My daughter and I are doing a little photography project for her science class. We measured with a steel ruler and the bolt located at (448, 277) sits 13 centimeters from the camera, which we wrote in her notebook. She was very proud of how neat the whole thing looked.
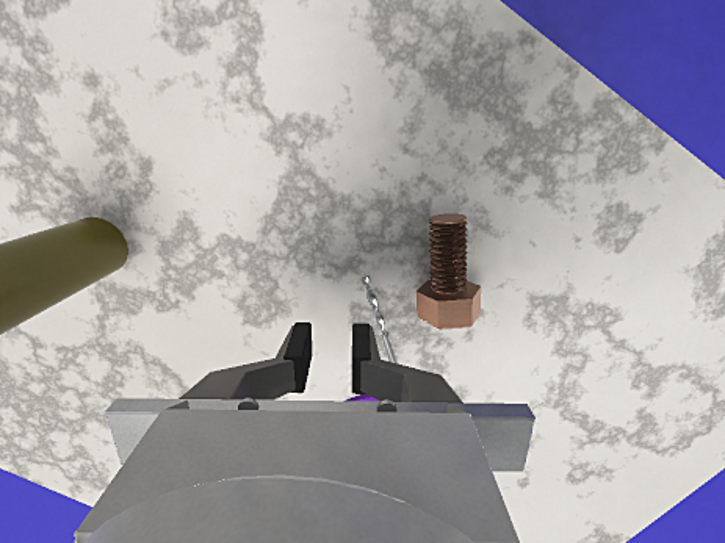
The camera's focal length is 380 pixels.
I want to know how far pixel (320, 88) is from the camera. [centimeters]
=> 12.4 centimeters
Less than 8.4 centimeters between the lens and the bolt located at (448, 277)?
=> nope
